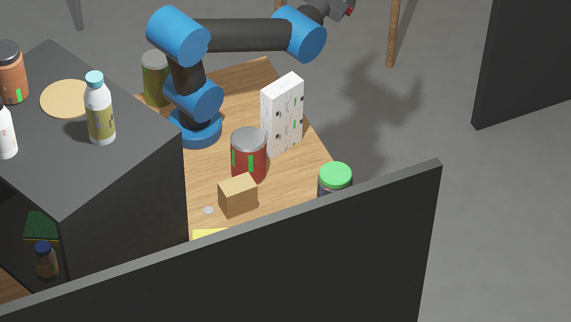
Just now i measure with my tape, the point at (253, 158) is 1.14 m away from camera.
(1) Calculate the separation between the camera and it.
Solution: 1.14 m.
